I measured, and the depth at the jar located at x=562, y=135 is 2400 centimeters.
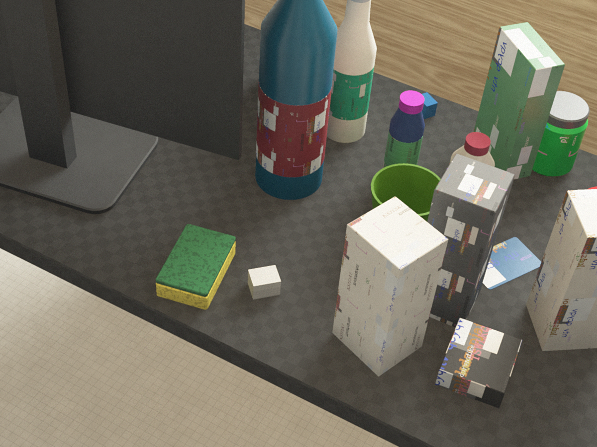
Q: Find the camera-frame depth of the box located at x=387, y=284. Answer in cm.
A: The box located at x=387, y=284 sits about 96.4 centimeters away.
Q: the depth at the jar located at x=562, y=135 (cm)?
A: I think there's been a mix-up: it looks like 124.9 centimeters, not 2400 centimeters.
